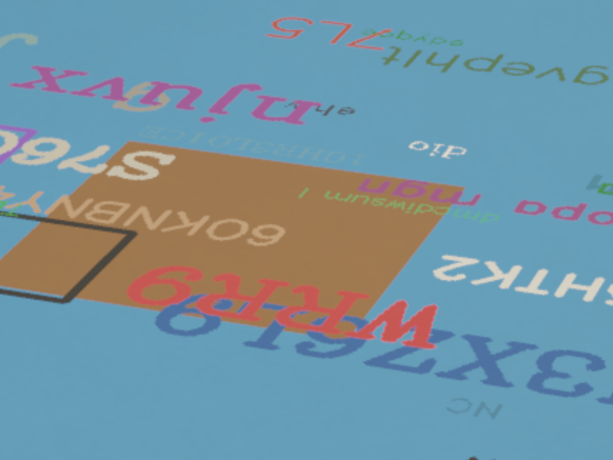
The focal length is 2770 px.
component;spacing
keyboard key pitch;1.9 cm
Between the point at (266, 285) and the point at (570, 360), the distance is 2.9 cm.
